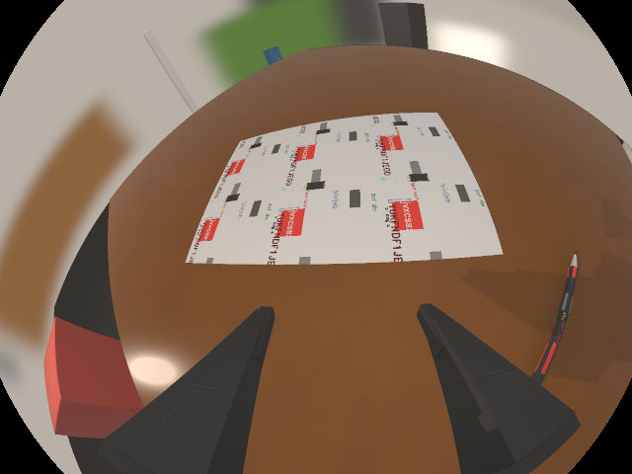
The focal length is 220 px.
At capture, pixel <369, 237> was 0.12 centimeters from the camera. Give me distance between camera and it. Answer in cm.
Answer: About 16.1 centimeters, going by the photo. Is 0.12 centimeters a typo?
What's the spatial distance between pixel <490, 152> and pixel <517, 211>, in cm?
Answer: 8.2 centimeters
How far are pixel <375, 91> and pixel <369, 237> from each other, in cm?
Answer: 28.1 centimeters
